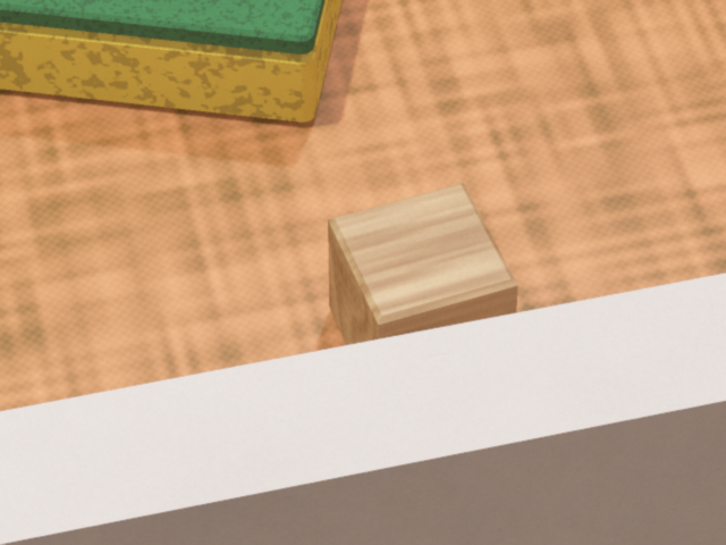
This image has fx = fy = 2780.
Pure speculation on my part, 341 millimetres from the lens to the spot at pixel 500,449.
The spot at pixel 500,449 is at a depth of 344 millimetres.
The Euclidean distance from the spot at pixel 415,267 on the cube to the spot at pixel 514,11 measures 113 millimetres.
